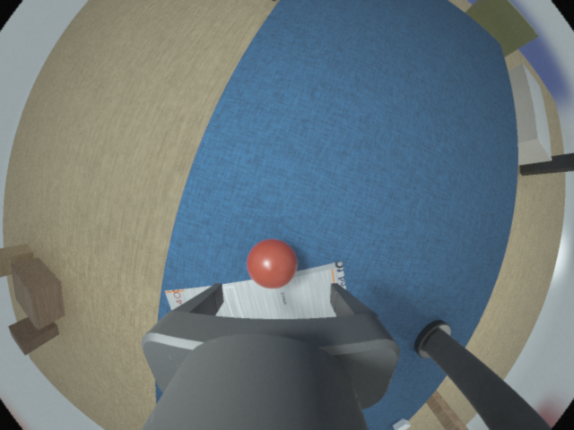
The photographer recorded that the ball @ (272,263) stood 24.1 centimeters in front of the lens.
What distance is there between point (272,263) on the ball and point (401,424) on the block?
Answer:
I get 65 centimeters.
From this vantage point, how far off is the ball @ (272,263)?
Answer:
It's 24.1 centimeters away.
